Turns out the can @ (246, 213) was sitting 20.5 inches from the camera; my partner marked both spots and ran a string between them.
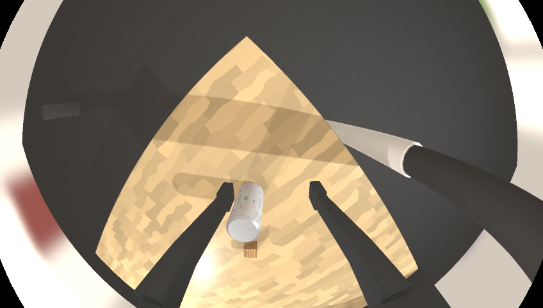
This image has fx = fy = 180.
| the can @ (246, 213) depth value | 20.5 inches |
